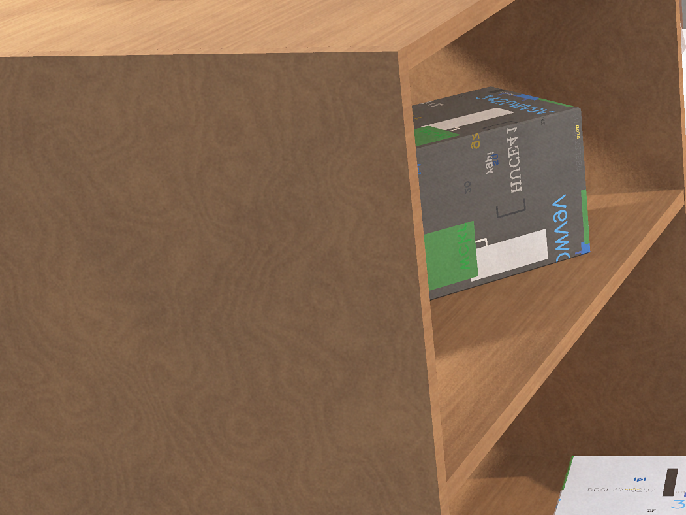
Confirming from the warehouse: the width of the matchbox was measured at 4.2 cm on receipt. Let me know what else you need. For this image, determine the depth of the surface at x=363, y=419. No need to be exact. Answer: 66 cm
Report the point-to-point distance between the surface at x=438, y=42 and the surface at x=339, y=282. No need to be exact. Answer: 9 cm
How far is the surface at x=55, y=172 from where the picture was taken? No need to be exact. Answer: 67 cm
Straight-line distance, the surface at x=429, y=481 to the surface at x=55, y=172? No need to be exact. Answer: 17 cm
